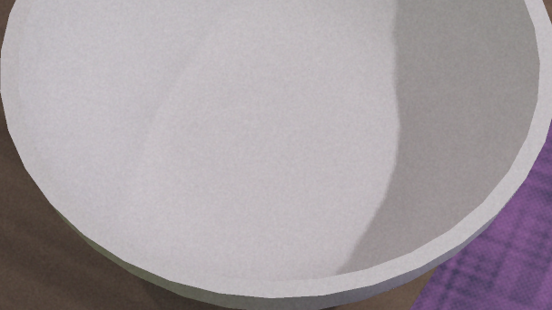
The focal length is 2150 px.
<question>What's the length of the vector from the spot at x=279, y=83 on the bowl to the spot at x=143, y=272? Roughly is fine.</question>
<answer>6 cm</answer>
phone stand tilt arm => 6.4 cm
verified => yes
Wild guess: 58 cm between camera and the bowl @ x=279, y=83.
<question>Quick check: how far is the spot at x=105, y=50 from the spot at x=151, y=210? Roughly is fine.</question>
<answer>3 cm</answer>
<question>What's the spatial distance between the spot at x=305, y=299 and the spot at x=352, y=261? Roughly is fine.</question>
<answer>3 cm</answer>
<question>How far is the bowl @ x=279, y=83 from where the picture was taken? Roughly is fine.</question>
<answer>38 cm</answer>
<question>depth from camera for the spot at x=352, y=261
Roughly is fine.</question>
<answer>36 cm</answer>
